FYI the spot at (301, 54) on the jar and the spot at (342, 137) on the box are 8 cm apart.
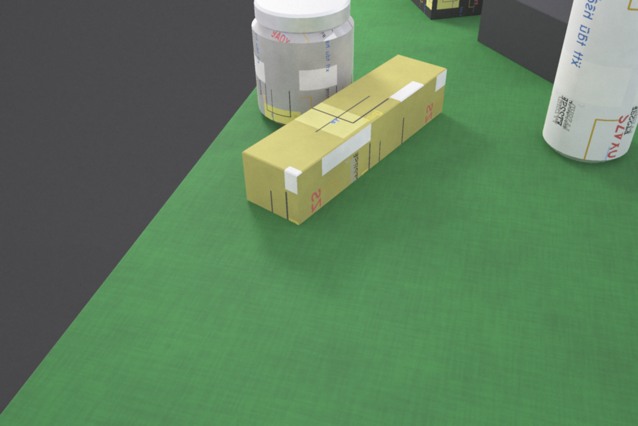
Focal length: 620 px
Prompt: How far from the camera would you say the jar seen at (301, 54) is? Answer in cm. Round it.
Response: About 43 cm

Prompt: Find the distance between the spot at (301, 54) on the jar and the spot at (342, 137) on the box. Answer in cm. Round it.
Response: 8 cm

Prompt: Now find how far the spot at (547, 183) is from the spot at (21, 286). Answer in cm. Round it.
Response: About 150 cm

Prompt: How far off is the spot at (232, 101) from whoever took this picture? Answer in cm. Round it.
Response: About 236 cm

